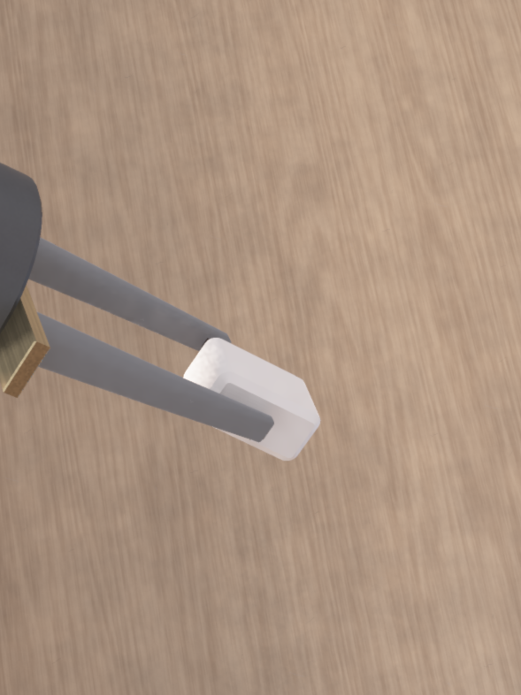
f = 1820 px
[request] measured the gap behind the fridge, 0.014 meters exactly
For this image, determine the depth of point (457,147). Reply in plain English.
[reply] Maybe 2.201 meters.
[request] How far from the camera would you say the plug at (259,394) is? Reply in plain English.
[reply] It's 0.647 meters away.
